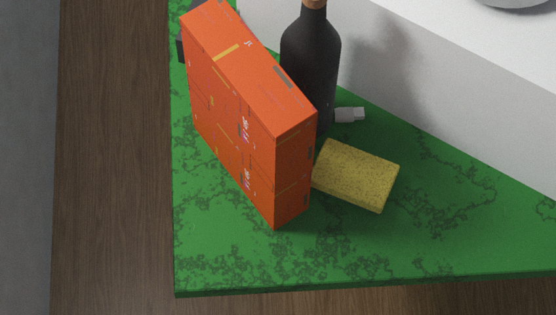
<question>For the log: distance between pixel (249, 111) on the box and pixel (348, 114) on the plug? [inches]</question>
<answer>Approximately 11.7 in.</answer>
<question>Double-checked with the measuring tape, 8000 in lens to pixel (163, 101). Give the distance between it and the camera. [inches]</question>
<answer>That 8000 in doesn't fit this picture. I'd estimate 89.1 in.</answer>
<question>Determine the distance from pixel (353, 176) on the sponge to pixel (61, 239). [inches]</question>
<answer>About 38.1 in apart.</answer>
